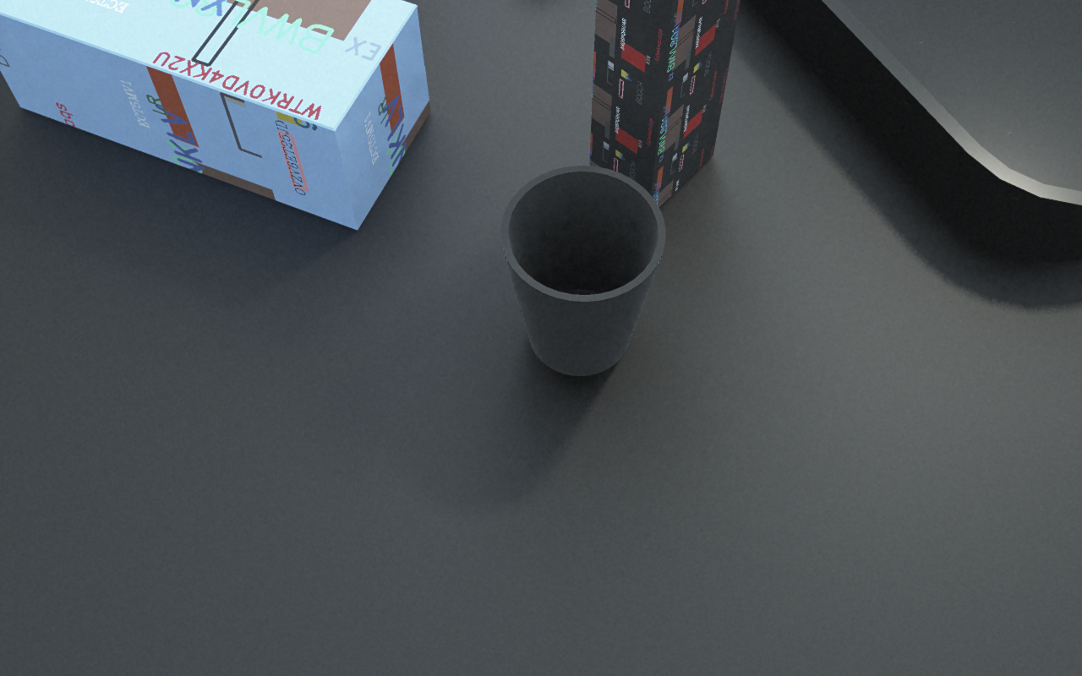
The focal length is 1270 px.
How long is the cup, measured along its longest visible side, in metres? 0.089
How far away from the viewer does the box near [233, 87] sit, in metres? 0.545
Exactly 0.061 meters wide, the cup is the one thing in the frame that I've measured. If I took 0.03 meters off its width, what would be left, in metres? 0.031
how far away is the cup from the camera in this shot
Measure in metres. 0.557
